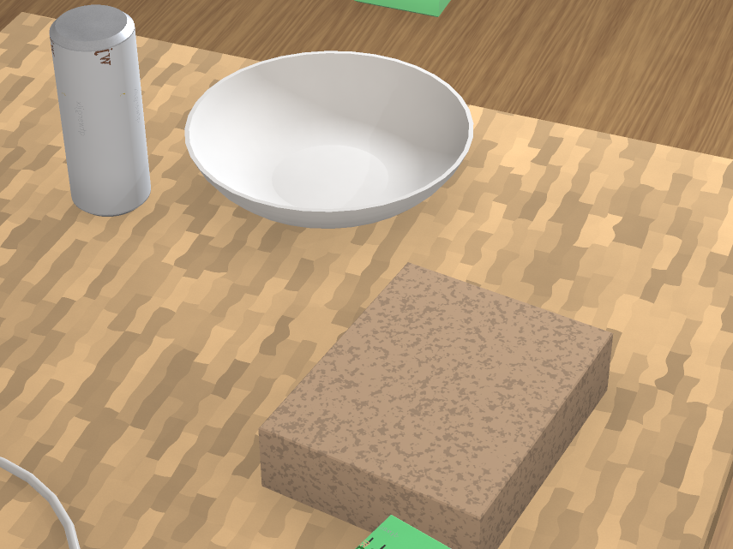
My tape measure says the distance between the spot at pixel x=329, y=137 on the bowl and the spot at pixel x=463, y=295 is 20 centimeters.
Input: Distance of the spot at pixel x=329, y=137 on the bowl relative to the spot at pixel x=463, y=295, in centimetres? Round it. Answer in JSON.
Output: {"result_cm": 20}
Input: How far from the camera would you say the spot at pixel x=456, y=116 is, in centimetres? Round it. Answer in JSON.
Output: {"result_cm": 97}
